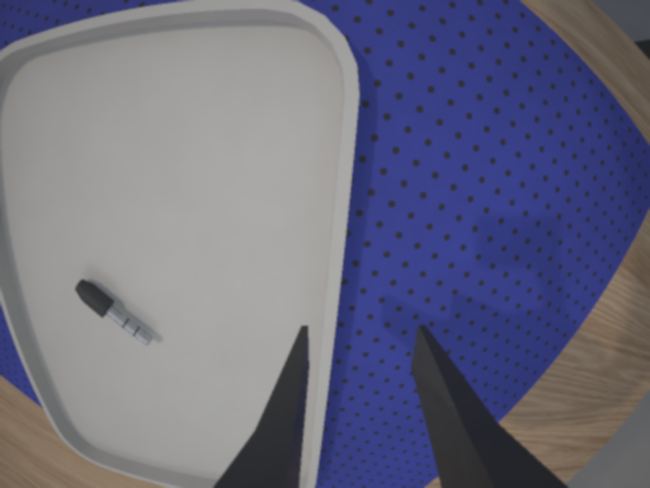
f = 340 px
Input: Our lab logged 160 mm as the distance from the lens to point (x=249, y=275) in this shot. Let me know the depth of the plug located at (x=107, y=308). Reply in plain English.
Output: 156 mm from the camera.
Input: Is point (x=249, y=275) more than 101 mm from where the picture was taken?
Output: yes
